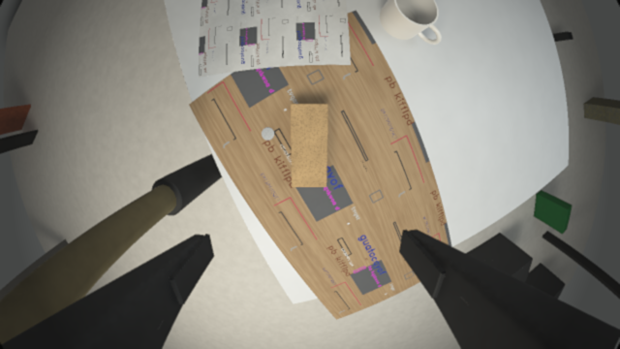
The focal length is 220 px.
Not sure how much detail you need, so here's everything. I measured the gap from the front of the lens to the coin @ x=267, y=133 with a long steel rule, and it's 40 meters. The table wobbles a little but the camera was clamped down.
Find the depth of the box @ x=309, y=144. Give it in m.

It's roughly 0.38 meters from the lens.

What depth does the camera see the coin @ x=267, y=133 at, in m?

It looks closer to 0.4 meters, so I'd double-check that 40 meters.

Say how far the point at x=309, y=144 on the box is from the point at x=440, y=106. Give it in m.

Roughly 0.288 meters.

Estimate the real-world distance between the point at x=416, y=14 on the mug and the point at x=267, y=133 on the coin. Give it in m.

The distance is about 0.392 meters.

